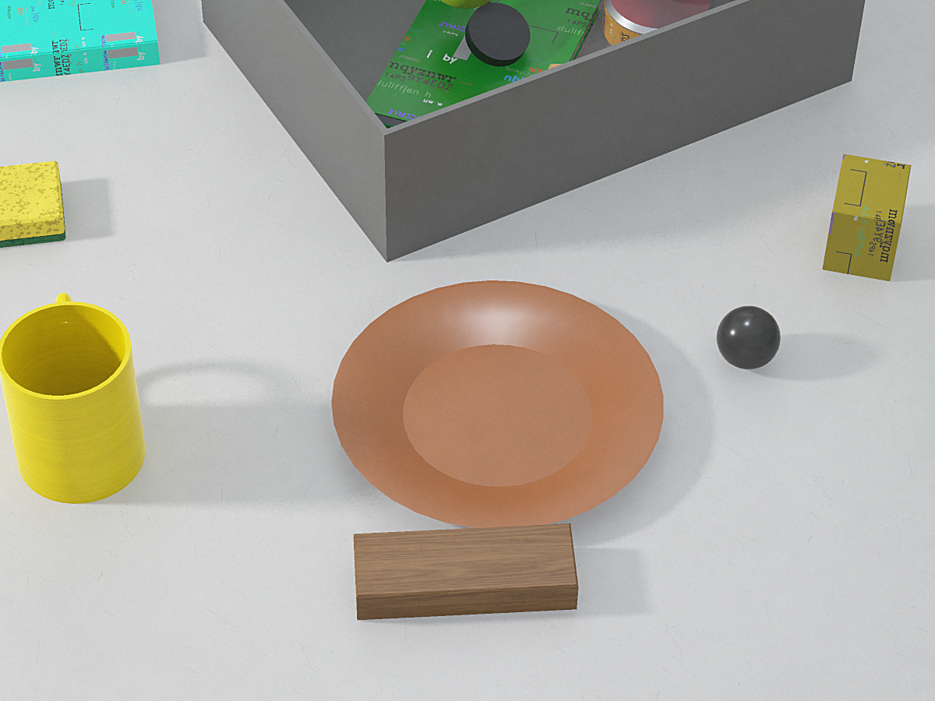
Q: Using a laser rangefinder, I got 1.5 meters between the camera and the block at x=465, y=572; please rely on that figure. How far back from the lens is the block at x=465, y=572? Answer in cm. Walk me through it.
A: Depth = 150.0 cm (as stated)
No estimate is needed, so the answer is 150.0 cm.
